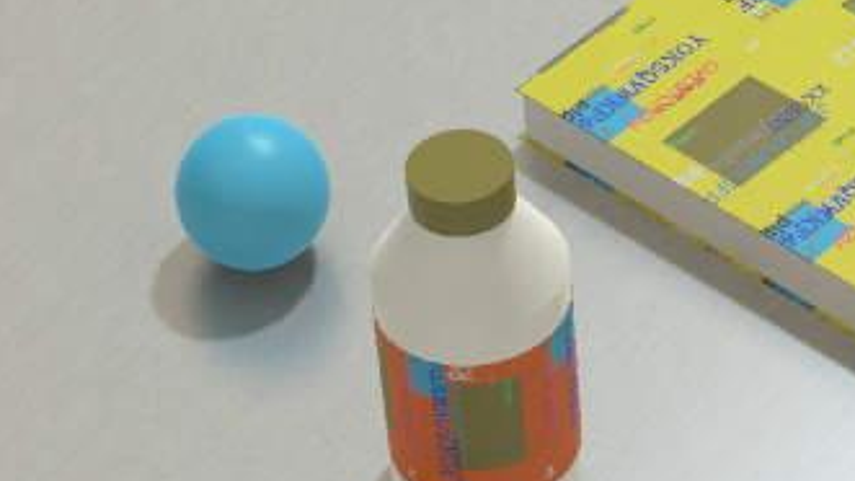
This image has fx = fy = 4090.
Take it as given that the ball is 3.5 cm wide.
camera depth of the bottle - 84.6 cm
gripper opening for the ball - 3.5 cm
